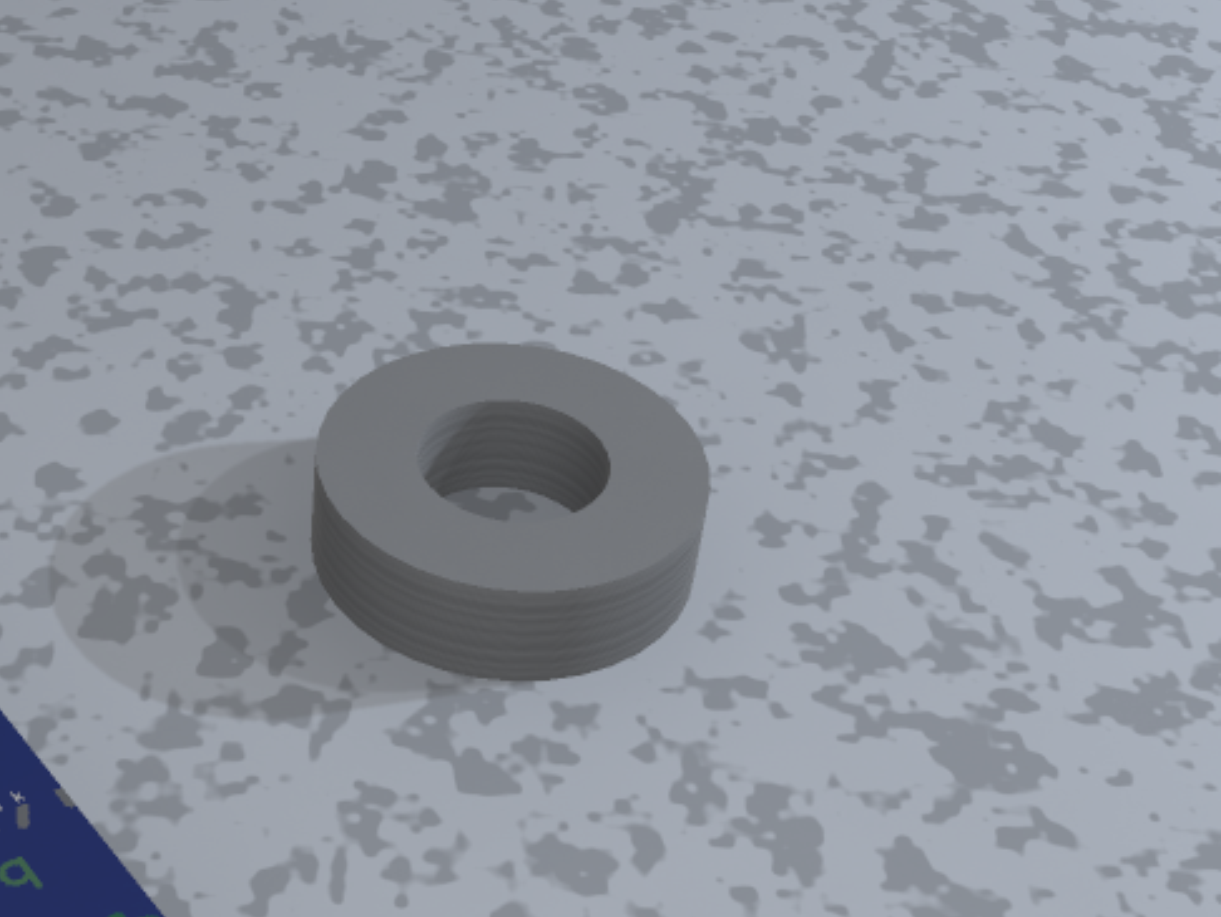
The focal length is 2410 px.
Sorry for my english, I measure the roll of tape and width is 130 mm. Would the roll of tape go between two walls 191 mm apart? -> Yes.
